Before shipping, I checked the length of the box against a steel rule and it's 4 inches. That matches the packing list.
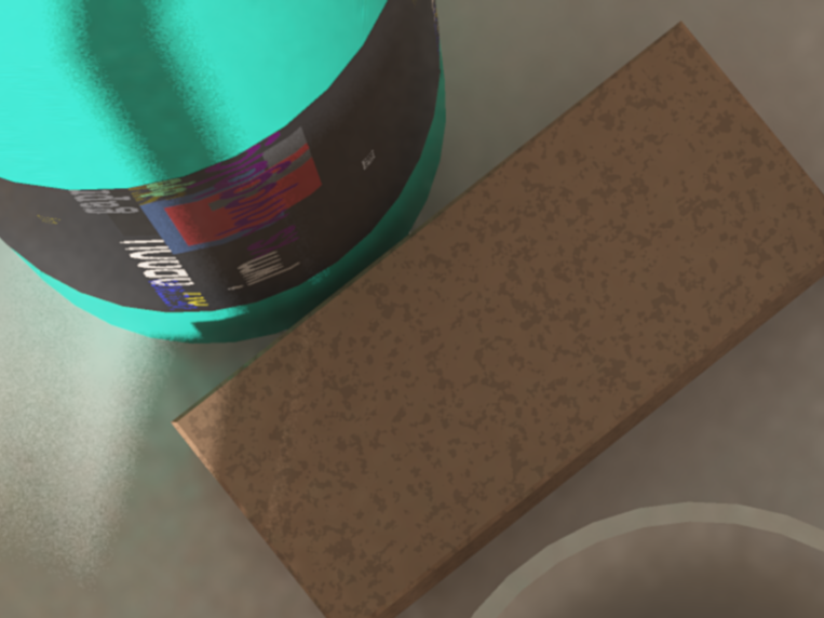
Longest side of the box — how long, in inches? 4
